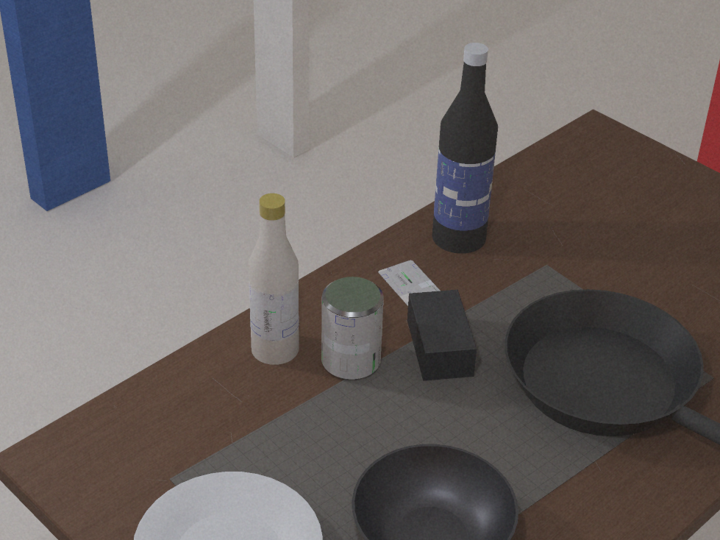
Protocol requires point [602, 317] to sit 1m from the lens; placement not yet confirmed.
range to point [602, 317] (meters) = 1.7
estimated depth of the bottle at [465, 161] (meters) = 1.72
